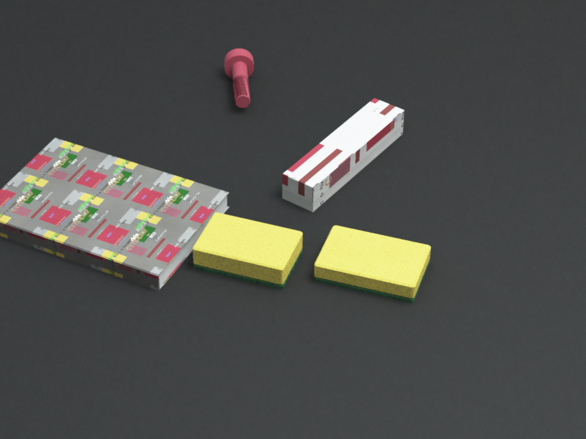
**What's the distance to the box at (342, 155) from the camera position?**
About 1.77 m

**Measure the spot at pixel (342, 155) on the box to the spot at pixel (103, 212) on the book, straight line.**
About 0.29 m

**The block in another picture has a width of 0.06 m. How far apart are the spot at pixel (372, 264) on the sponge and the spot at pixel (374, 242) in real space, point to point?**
About 0.04 m

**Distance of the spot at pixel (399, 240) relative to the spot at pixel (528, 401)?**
About 0.25 m

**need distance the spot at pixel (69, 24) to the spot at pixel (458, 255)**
About 0.69 m

